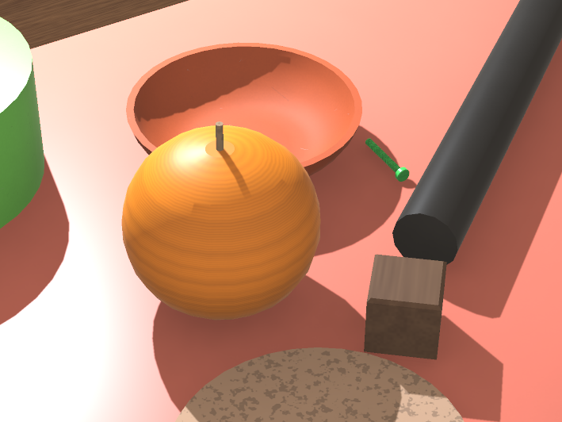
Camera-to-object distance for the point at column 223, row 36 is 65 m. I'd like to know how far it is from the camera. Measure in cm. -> About 65 cm, going by the photo. Is 65 m a typo?
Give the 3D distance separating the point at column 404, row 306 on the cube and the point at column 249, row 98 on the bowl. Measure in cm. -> About 15.9 cm.
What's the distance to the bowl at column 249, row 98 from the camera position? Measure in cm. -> 60.1 cm or so.
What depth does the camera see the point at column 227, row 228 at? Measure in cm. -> Depth: 46.3 cm.
